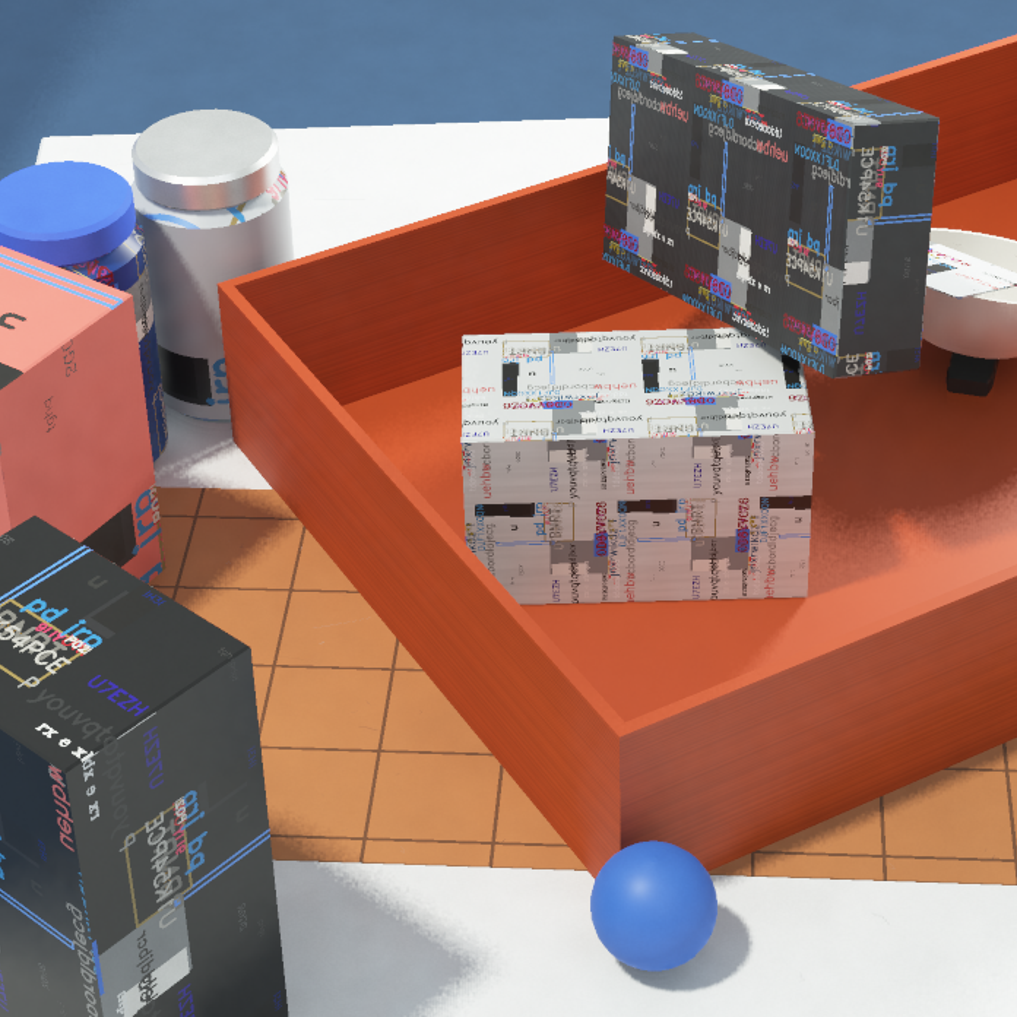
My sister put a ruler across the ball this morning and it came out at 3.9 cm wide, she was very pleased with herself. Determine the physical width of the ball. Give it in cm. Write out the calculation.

Real span = 3.9 cm (given)
No estimate is needed, so the answer is 3.9 cm.
